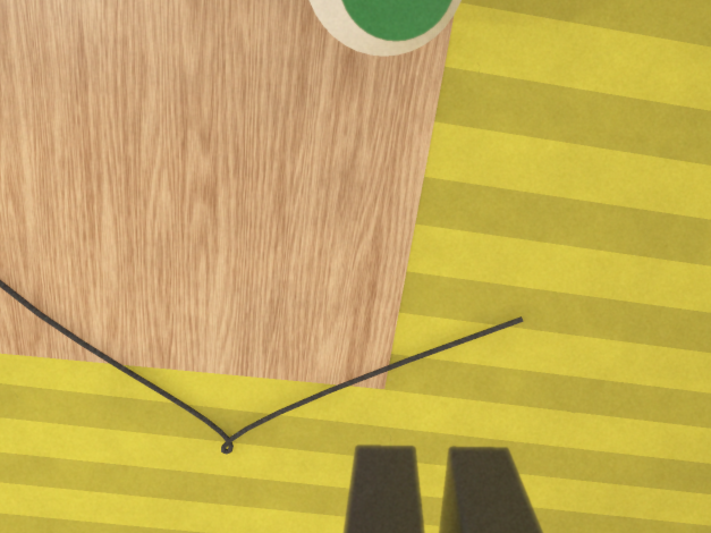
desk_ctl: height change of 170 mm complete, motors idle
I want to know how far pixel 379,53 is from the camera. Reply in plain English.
Close to 214 mm.
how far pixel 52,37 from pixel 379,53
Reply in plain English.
I'd say 193 mm.
